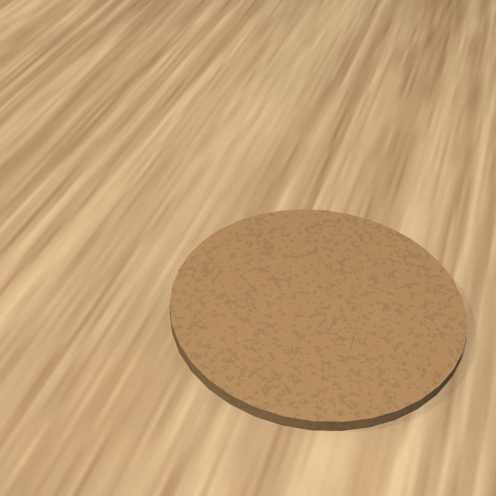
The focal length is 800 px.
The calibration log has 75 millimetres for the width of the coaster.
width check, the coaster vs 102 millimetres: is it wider no
